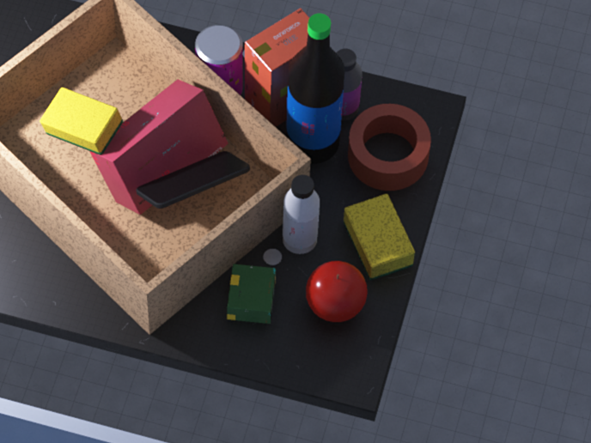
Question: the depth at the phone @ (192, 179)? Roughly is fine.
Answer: Its depth is about 3.2 m.

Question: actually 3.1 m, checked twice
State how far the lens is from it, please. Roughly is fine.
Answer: You said it's 3.1 m.

